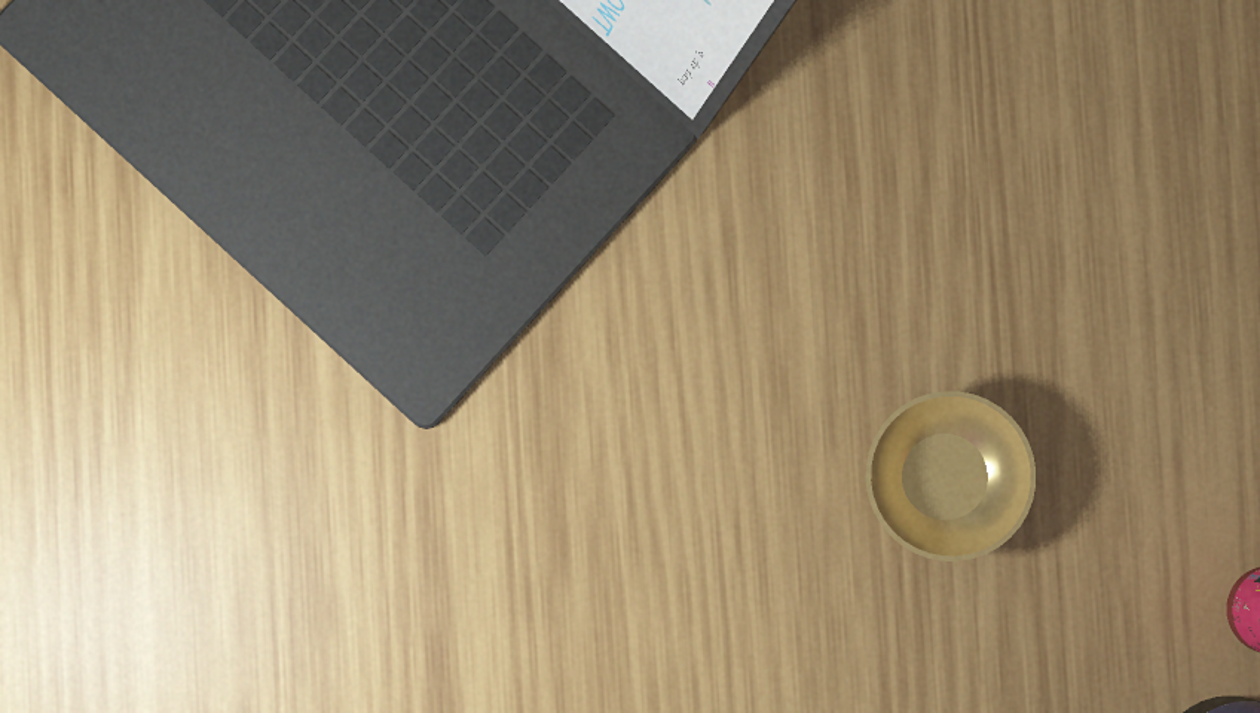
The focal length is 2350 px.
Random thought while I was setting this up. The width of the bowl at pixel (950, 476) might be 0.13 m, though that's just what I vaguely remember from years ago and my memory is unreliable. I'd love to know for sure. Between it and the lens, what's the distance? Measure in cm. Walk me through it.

Physical size ≈ 9.5 cm
Edge pixels: (866, 476), (1034, 476)
Size in the image = 1034 - 866 = 168 px
Depth = focal length × physical size / size in the image = 2350 × 9.5 / 168 = 132.9 cm
